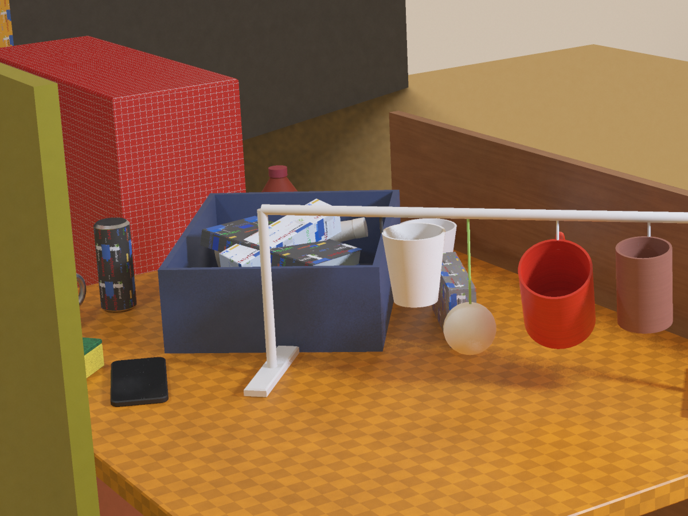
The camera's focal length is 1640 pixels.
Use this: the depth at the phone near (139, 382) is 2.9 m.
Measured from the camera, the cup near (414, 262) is 2.8 m away.
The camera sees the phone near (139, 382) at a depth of 2.9 m.
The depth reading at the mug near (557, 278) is 2.8 m.
